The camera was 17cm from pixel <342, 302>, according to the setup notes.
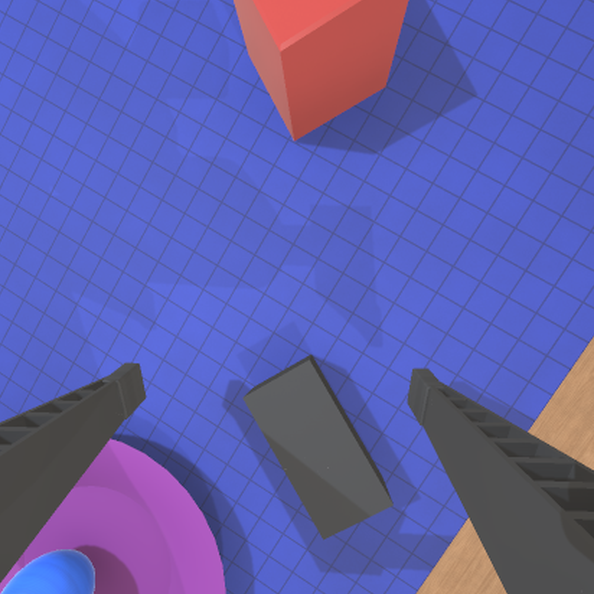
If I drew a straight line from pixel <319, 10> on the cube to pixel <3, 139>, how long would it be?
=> 21.5cm
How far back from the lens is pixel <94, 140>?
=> 19.4cm
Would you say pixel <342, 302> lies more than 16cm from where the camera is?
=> Yes
